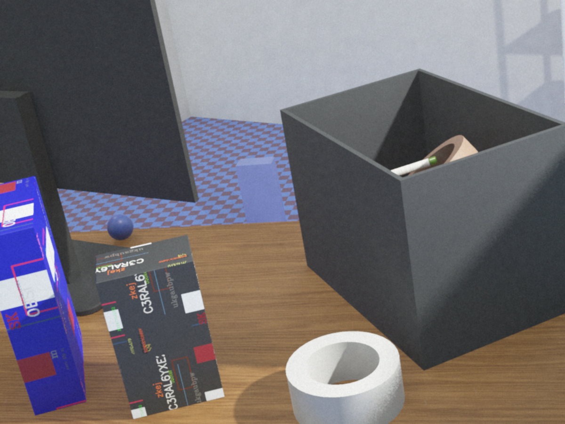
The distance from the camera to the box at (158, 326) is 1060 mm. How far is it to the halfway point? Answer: 530 mm.
